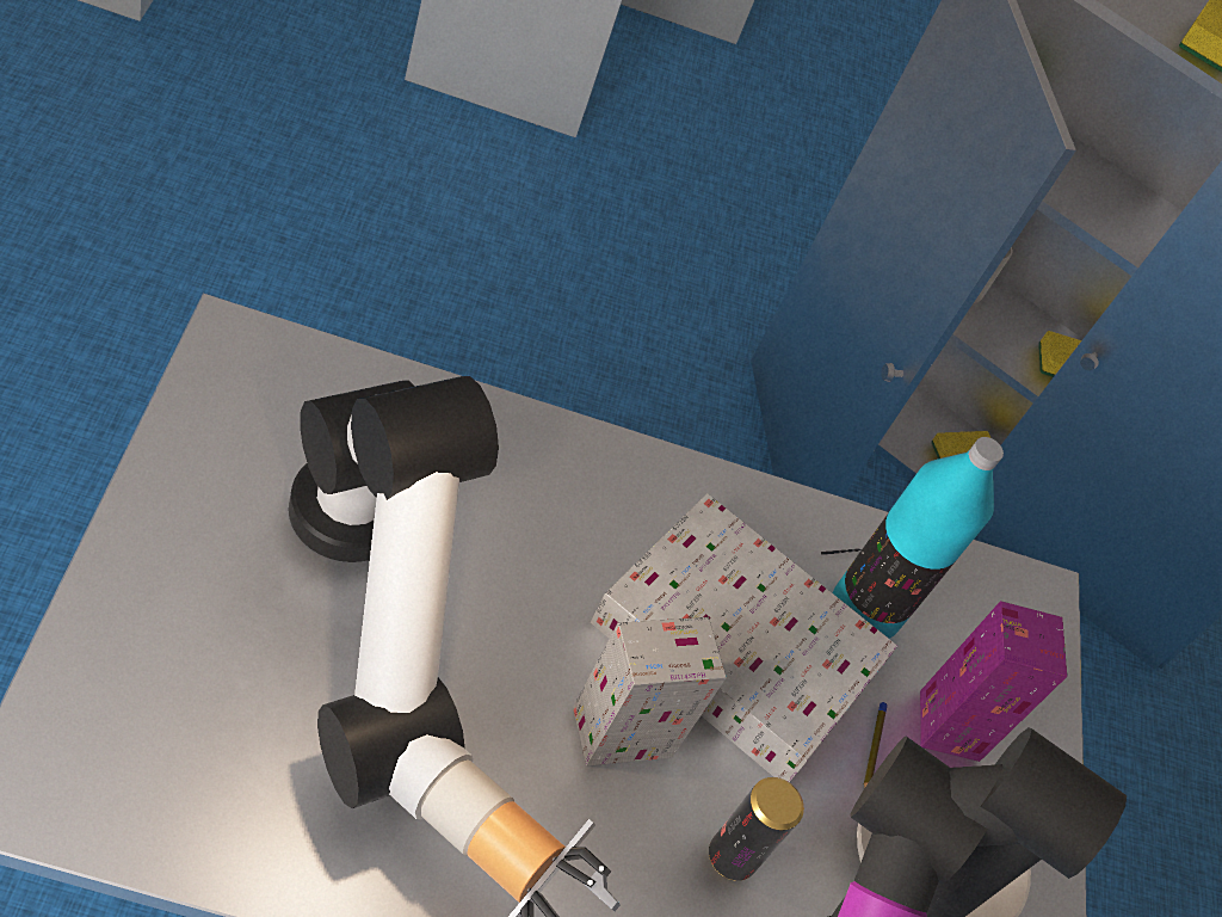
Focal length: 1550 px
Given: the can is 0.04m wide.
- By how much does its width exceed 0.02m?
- It works out to 0.02m.
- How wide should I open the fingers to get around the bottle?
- 0.07m wide.
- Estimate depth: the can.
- 1.14m.
